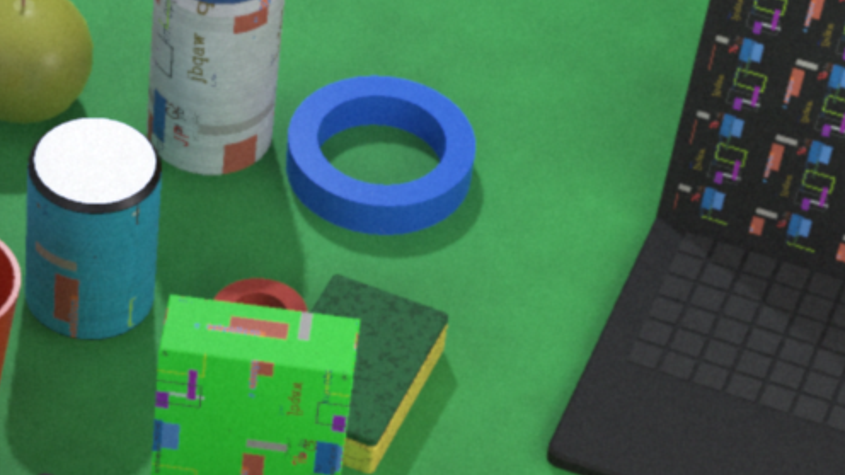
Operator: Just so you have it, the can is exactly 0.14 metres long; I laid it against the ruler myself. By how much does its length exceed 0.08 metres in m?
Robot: 0.06
